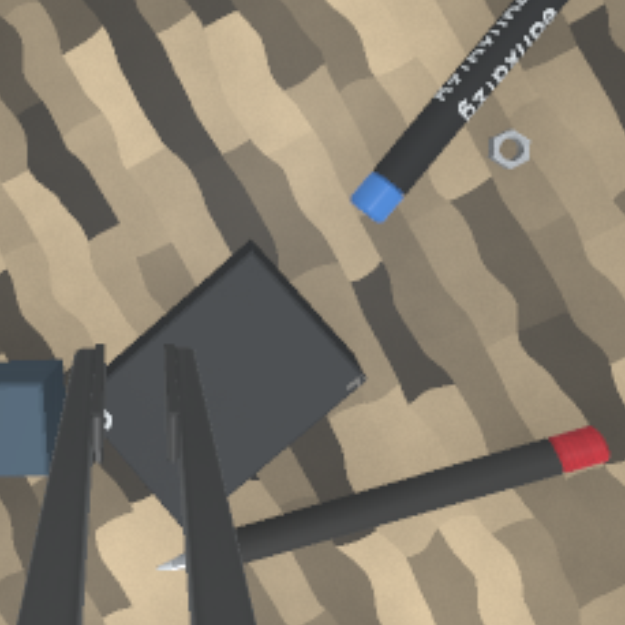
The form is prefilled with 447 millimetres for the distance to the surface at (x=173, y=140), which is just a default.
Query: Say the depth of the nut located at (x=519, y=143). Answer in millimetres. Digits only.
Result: 226
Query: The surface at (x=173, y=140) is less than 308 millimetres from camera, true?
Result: yes
